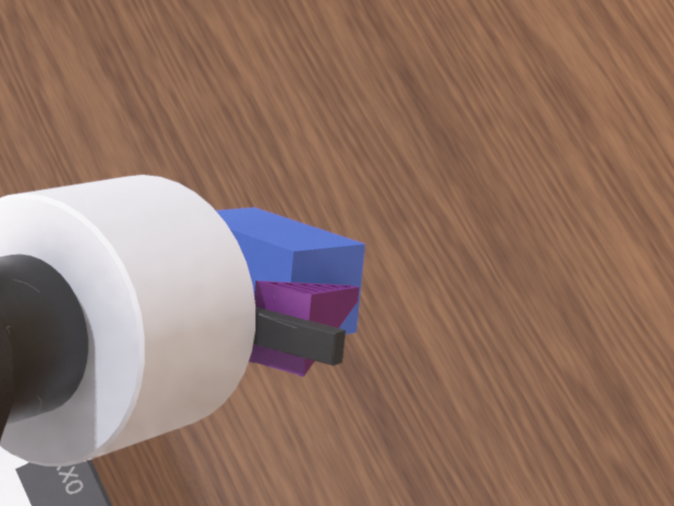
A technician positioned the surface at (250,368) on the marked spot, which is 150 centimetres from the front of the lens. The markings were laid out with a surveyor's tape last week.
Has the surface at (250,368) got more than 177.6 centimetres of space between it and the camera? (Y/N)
N.

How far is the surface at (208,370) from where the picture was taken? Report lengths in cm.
52.8 centimetres.

